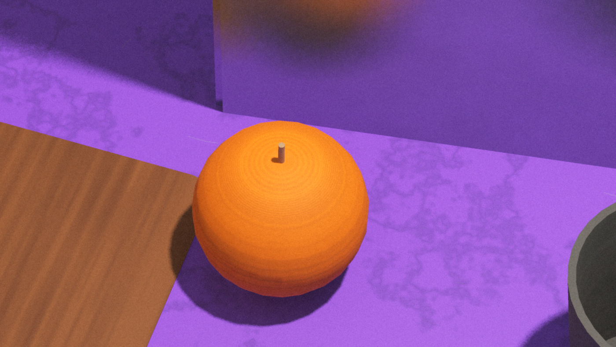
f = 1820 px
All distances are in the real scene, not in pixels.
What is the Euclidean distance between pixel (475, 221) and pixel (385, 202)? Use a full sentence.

The Euclidean distance from pixel (475, 221) to pixel (385, 202) measures 3.9 centimeters.

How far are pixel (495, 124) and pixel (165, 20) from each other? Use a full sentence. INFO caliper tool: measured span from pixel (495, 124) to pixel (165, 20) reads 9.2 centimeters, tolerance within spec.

Measured in 3D, the distance from pixel (495, 124) to pixel (165, 20) is 9.2 centimeters.

